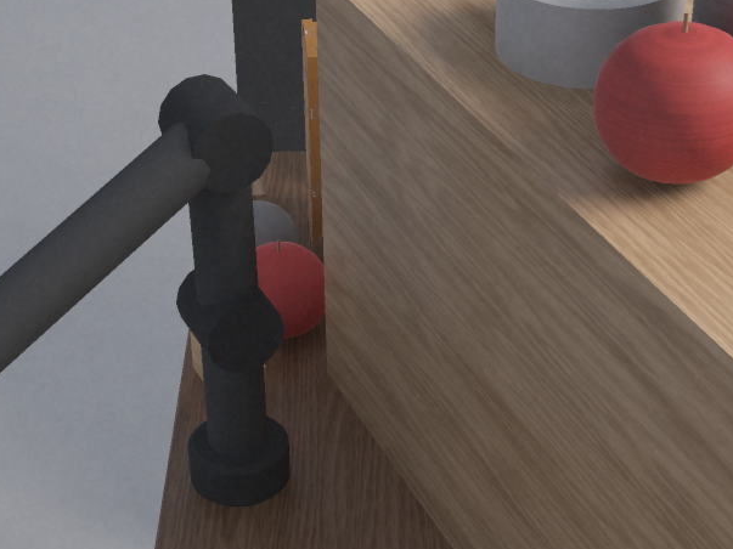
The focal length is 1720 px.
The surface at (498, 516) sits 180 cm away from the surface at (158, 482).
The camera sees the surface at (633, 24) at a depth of 104.7 cm.
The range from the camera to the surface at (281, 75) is 214.2 cm.
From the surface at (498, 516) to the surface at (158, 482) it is 180 cm.
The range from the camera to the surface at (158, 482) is 288.7 cm.
